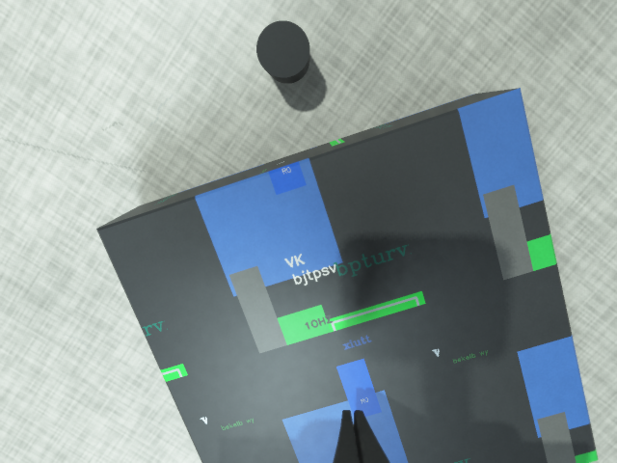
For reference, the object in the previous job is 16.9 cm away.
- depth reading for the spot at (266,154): 17.6 cm
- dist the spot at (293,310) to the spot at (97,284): 9 cm
